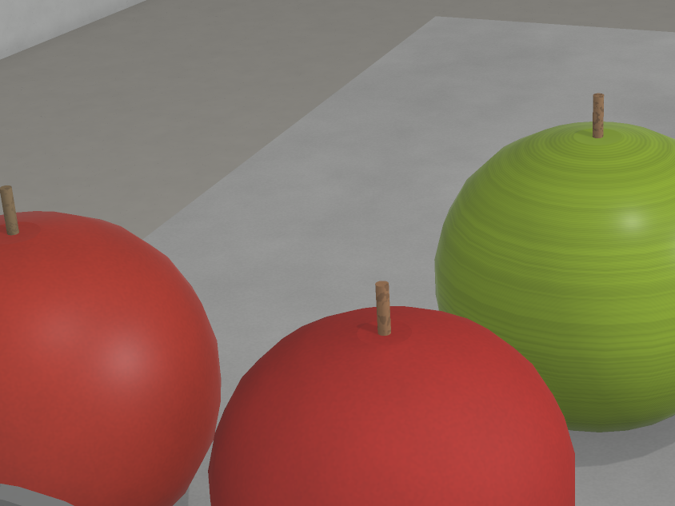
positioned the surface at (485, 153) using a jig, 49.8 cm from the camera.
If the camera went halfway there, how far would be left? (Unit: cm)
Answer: 24.9
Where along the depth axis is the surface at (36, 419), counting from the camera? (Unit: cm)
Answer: 26.5
